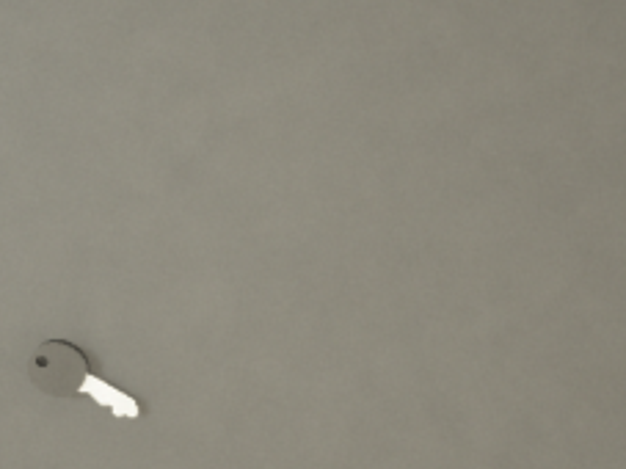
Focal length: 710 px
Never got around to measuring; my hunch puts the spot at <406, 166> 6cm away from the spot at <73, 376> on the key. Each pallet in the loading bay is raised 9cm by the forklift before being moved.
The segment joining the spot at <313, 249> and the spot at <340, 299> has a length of 2cm.
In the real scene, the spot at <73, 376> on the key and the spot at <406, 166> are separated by 12cm, point to point.
